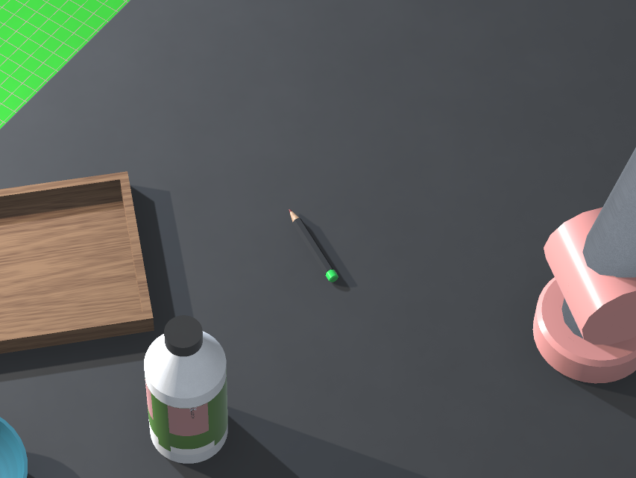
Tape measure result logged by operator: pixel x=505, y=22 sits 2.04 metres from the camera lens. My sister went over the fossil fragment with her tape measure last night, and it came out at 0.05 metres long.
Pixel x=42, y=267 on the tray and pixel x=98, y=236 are 0.06 metres apart.
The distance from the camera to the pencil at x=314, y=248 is 1.86 metres.
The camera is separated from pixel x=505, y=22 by 2.04 metres.
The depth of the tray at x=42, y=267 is 1.85 metres.
